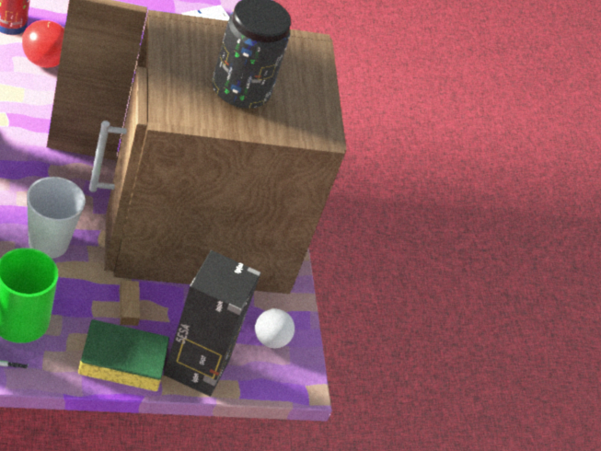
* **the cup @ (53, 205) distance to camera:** 1.98m
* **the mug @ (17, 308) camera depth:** 1.81m
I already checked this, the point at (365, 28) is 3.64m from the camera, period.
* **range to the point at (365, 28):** 3.64m
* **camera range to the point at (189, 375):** 1.87m
